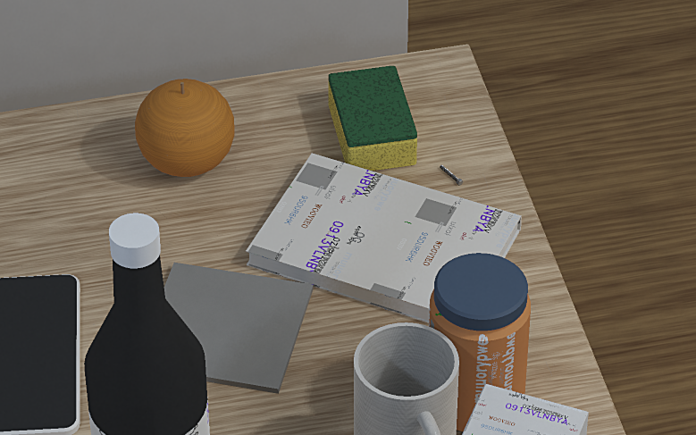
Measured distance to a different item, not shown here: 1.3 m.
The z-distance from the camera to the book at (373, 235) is 1.9 m.
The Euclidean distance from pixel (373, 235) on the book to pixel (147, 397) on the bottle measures 0.4 m.
